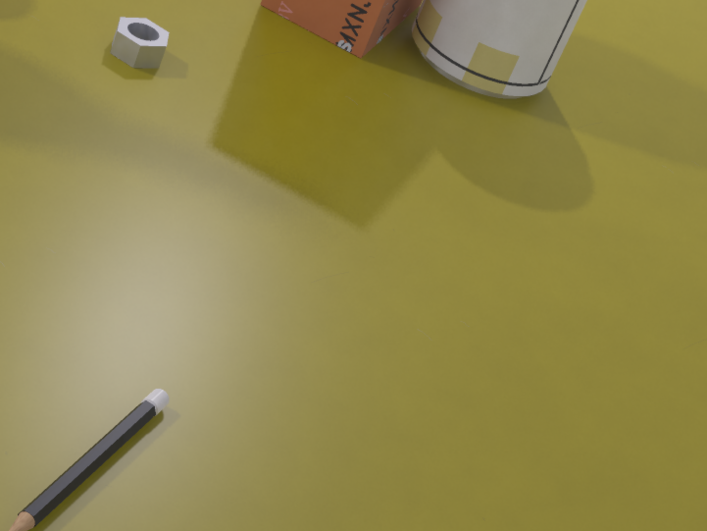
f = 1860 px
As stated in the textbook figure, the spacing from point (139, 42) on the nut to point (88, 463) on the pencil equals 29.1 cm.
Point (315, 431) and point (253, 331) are 5.8 cm apart.
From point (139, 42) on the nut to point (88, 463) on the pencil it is 29.1 cm.
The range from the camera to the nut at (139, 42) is 88.2 cm.
